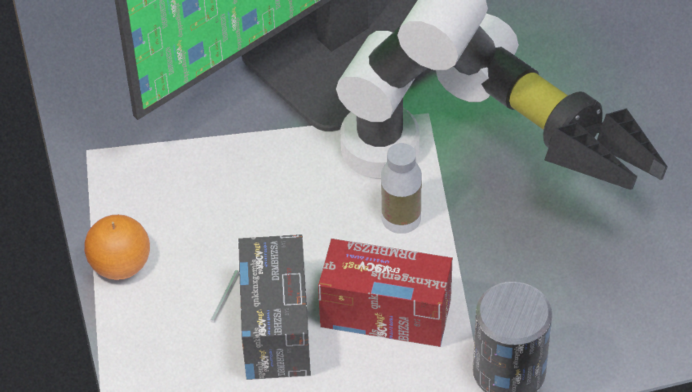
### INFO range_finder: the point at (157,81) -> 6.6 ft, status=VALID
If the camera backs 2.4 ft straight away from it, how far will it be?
9 ft

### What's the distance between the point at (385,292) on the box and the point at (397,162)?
about 0.5 ft

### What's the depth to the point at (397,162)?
about 6.5 ft

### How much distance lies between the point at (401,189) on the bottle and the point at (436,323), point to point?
about 0.5 ft

